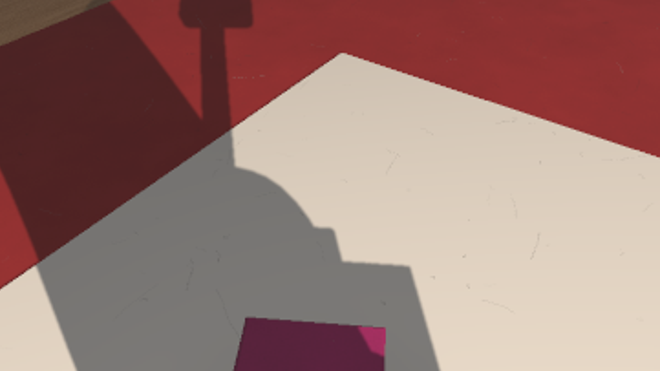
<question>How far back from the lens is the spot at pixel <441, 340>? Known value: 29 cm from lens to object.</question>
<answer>29 cm</answer>
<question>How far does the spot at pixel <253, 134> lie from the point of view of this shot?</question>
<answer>41.7 cm</answer>
